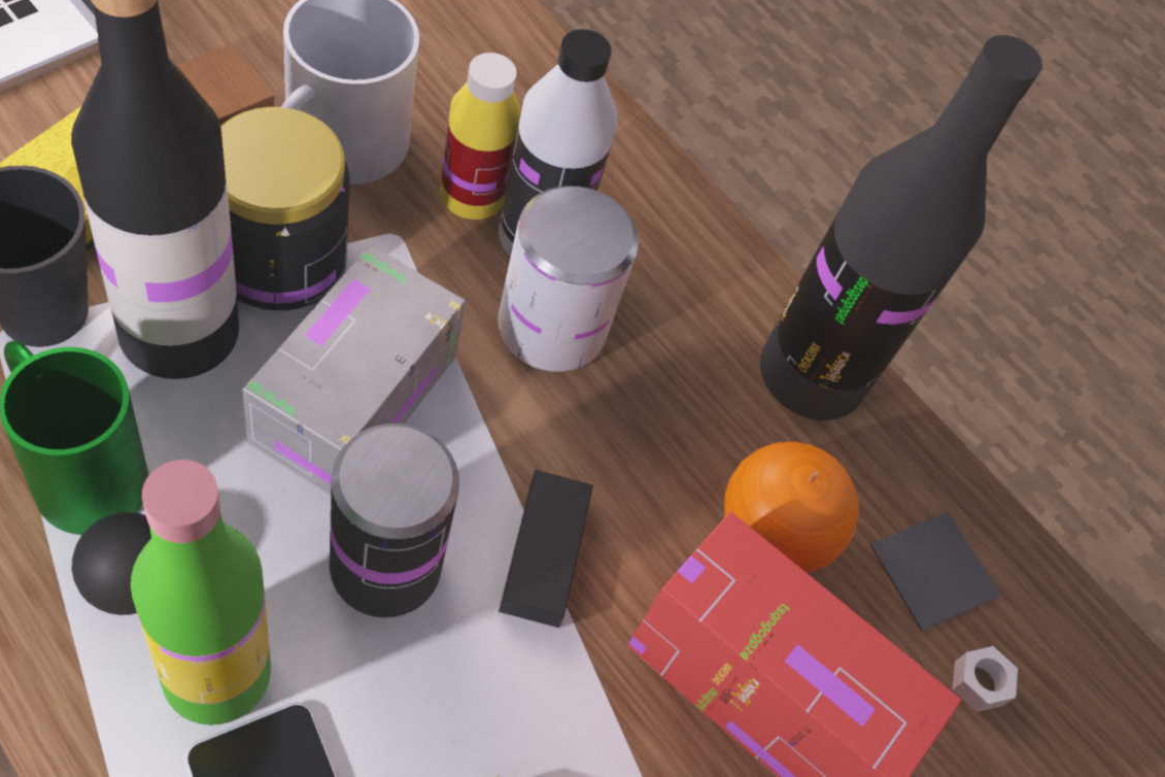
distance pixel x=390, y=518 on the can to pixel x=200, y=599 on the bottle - 0.11 metres
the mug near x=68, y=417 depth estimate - 0.76 metres
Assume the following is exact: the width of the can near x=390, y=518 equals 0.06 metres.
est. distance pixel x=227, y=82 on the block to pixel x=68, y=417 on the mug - 0.28 metres
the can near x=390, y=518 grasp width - 0.06 metres
